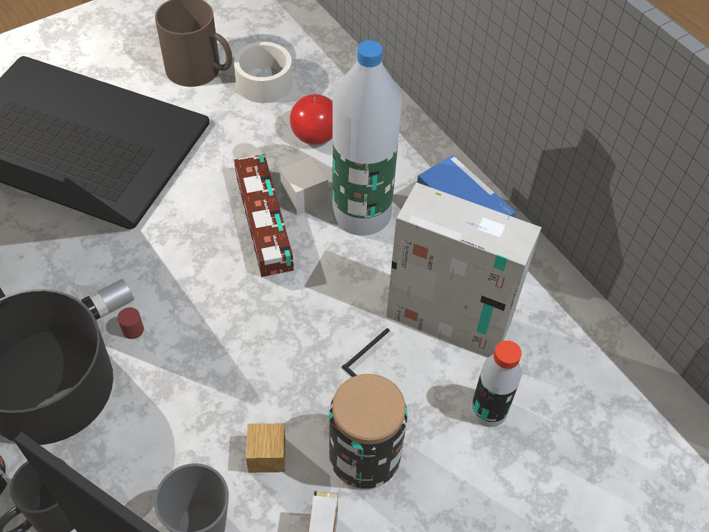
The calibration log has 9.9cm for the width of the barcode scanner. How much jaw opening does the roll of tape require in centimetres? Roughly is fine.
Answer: 9cm
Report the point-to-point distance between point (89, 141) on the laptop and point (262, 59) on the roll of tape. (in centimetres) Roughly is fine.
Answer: 32cm
